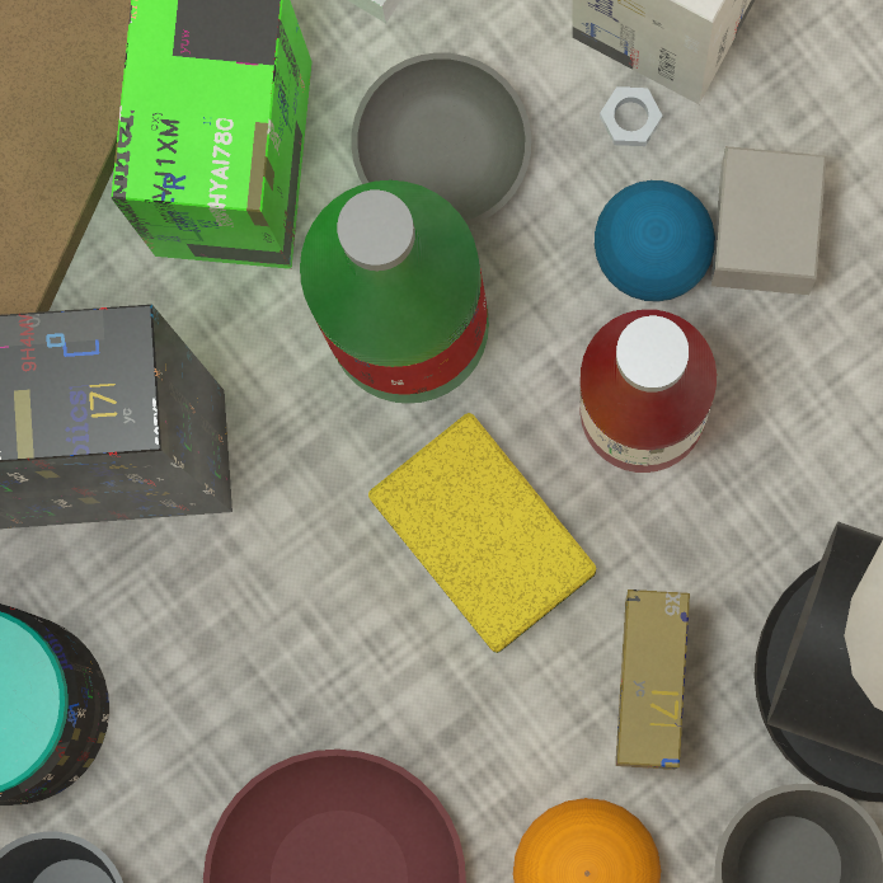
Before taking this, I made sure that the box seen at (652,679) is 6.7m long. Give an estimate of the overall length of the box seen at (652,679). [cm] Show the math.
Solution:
6.7m can't be right, so I'll go by the picture.
Depth: about 171.9 cm
Edge pixels: (647, 766), (658, 591)
Size in pixels = sqrt((658 - 647)^2 + (766 - 591)^2) = 175 px
Focal length: about 3840 px
Actual size = depth * size in pixels / focal length = 171.9 * 175 / 3840 = 7.8 cm
